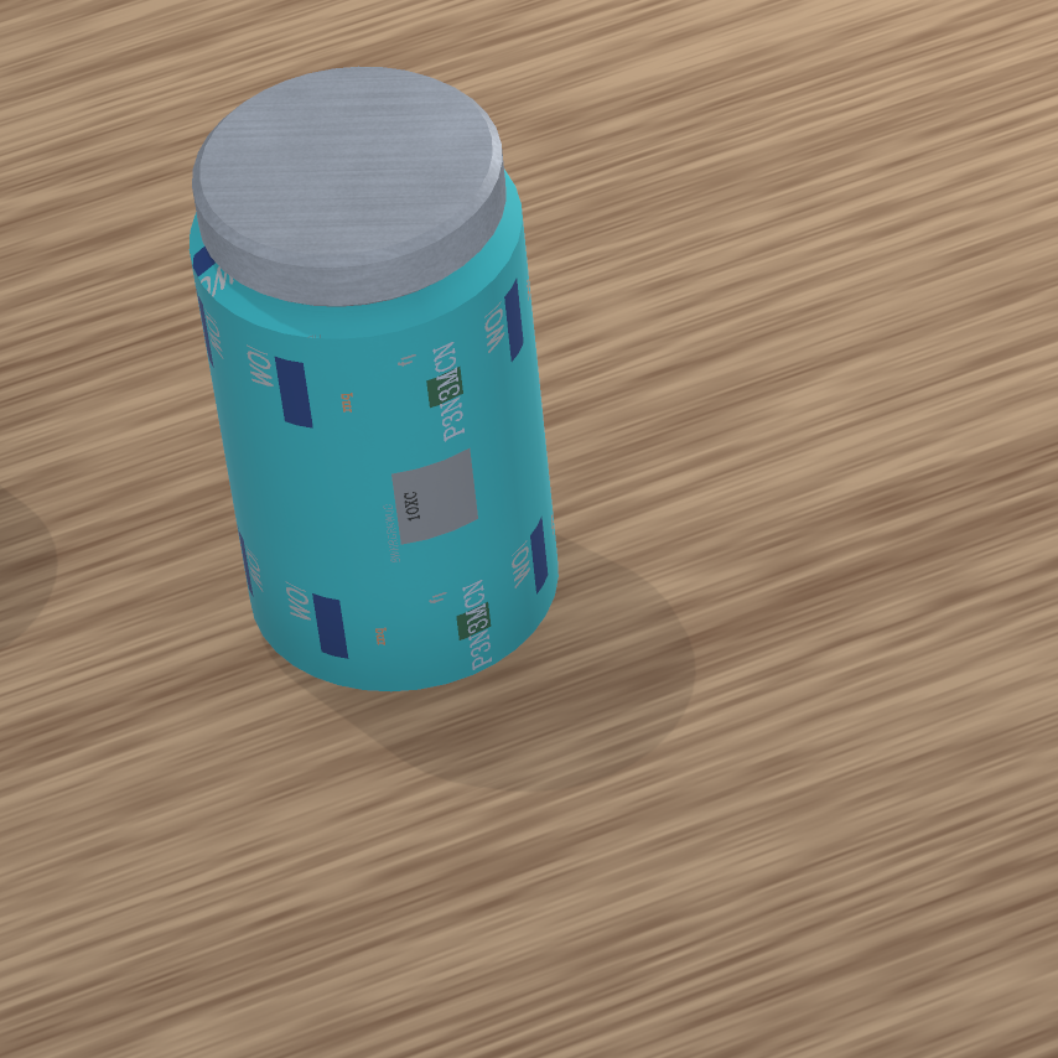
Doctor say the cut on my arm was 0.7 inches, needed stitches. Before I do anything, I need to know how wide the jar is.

2.9 inches.

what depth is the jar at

37.5 inches.

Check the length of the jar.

5.9 inches.

